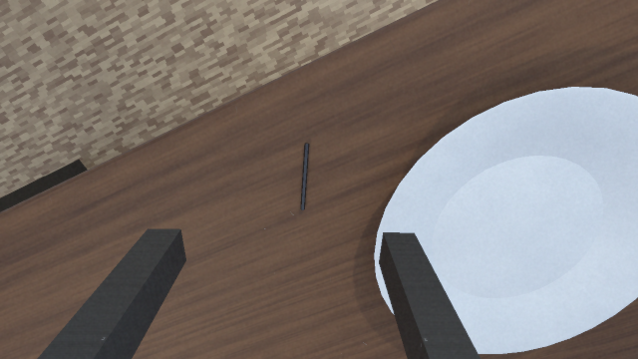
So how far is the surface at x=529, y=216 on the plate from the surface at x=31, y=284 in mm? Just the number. 428
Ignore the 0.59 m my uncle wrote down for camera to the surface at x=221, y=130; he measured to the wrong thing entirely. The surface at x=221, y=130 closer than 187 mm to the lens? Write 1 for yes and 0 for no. 0
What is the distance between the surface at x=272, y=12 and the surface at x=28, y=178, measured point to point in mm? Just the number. 1068
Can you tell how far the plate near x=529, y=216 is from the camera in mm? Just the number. 249
